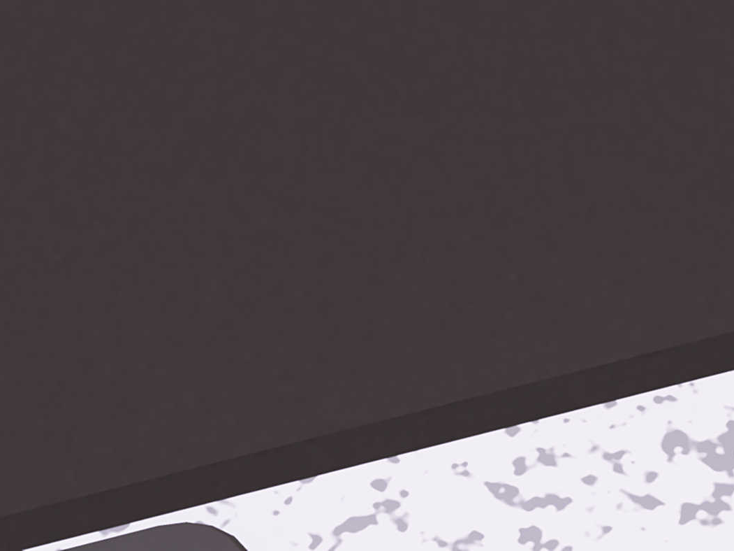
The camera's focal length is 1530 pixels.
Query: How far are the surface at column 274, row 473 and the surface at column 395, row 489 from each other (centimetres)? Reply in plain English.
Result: A string stretched from the surface at column 274, row 473 to the surface at column 395, row 489 would measure 14.5 centimeters.
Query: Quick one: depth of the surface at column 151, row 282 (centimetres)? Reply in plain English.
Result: The depth at the surface at column 151, row 282 is 25.2 centimeters.
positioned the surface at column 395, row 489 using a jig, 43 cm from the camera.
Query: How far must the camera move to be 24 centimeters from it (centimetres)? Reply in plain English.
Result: That comes to 19 centimeters.
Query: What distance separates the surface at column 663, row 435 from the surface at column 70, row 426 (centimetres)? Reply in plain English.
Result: The distance from the surface at column 663, row 435 to the surface at column 70, row 426 is 20.8 centimeters.
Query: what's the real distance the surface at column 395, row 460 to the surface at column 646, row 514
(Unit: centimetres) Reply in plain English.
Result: The surface at column 395, row 460 and the surface at column 646, row 514 are 7.3 centimeters apart.
